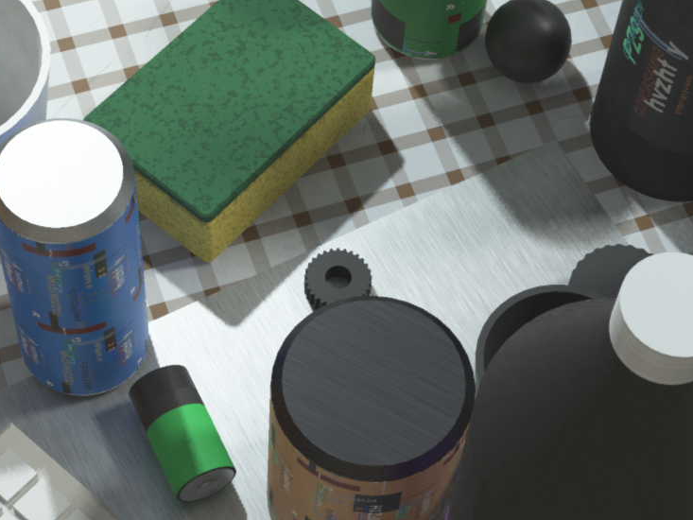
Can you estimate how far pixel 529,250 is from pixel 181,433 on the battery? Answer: 0.182m
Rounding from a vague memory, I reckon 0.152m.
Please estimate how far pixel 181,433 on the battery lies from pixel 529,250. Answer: 0.182m
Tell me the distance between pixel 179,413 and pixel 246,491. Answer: 0.044m
